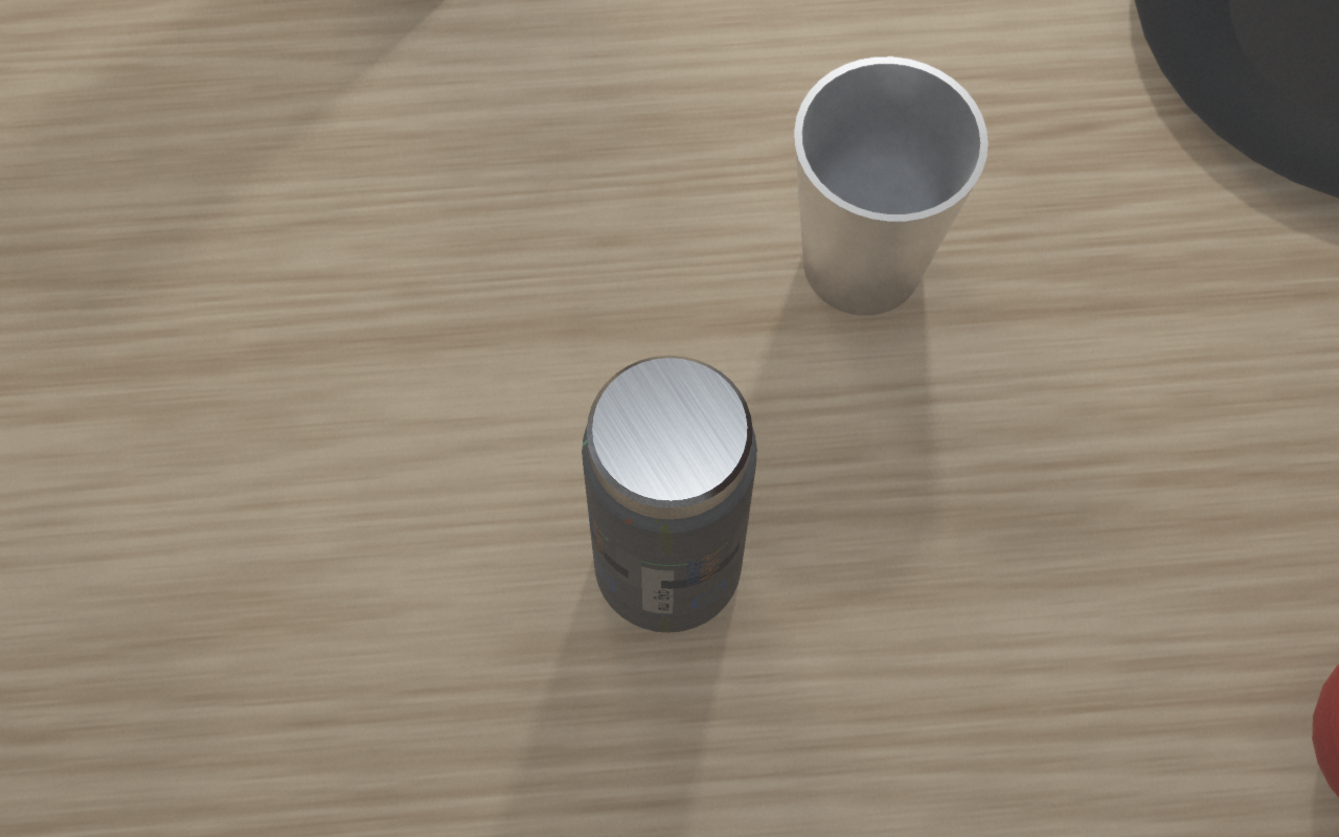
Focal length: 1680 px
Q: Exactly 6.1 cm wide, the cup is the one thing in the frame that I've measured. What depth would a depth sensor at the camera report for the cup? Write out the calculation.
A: True size: about 6.1 cm (from the question)
Endpoints: (795, 137), (950, 225)
Size in pixels = sqrt((950 - 795)^2 + (225 - 137)^2) = 178 px
Depth = focal length * true size / size in pixels = 1680 * 6.1 / 178 = 57.6 cm
